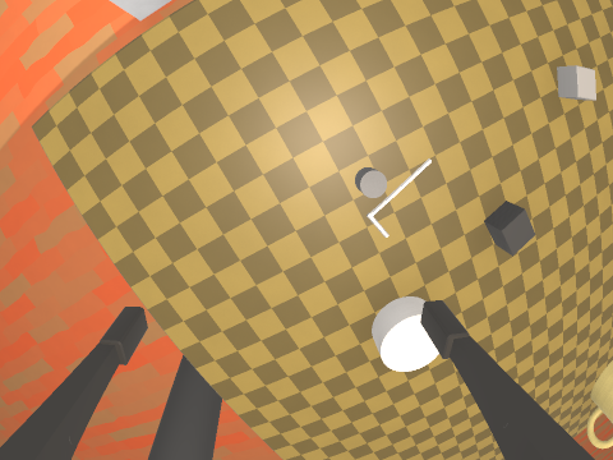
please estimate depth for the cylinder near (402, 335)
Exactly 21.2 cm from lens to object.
21.2 cm
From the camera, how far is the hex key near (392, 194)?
Approximately 20.5 cm
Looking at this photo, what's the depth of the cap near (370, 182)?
Approximately 19 cm
